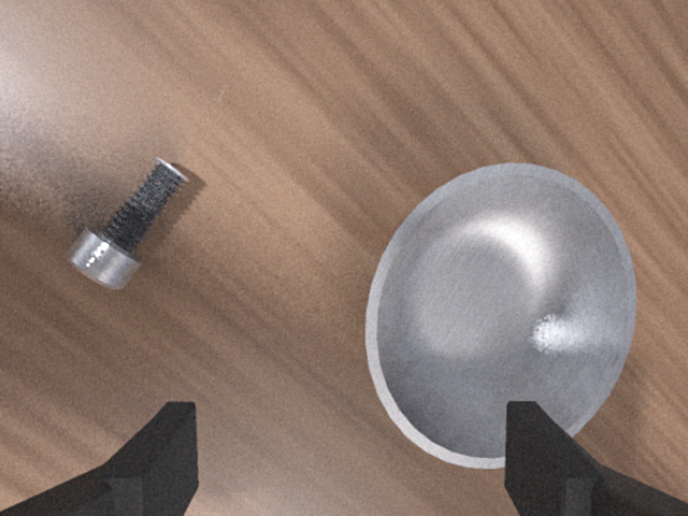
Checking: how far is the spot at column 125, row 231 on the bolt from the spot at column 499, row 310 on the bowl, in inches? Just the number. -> 4
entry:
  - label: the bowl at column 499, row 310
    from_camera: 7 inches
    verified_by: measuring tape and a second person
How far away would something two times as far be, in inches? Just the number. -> 14
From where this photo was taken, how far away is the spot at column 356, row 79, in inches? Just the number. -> 6
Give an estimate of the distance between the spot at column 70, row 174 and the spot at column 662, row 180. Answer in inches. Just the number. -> 7
